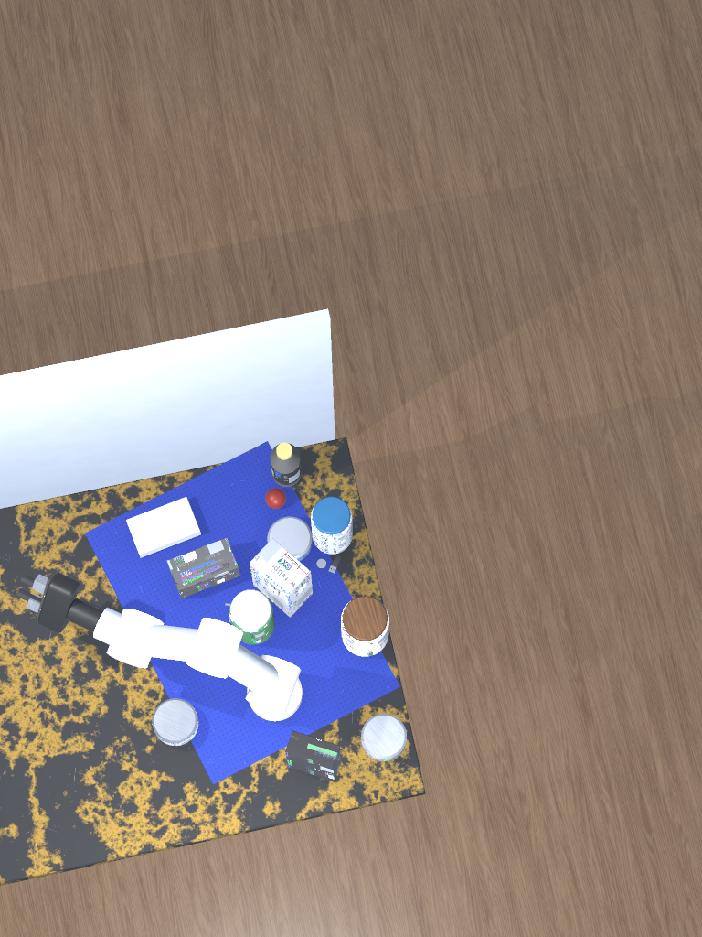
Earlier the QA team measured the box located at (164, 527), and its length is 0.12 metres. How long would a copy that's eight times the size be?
0.96 metres.
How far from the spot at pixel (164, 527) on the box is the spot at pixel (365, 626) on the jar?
0.46 metres.
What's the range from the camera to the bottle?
4.51 metres.
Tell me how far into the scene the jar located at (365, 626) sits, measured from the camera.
4.41 metres.
